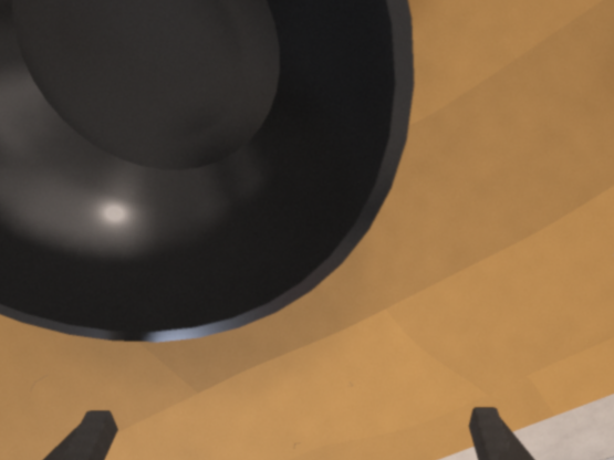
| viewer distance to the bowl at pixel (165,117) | 4.4 inches. |
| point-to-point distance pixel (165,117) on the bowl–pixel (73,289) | 1.8 inches. |
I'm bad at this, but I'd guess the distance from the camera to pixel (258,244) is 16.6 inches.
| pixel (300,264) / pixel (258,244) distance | 0.6 inches. |
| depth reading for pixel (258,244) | 4.3 inches. |
